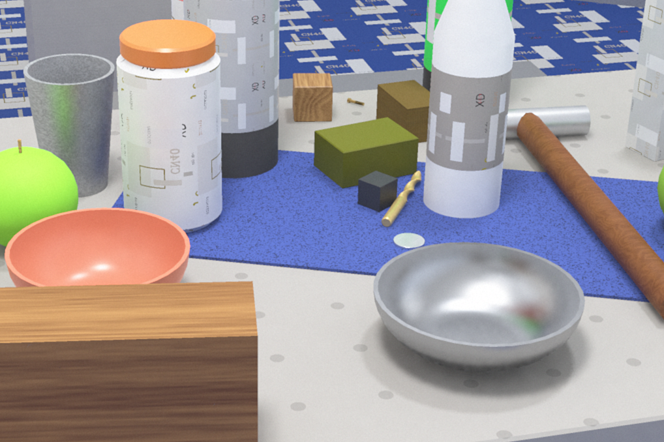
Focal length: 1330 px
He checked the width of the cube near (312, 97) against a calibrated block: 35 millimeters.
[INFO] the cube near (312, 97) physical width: 35 millimeters
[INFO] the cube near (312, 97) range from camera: 1189 millimeters
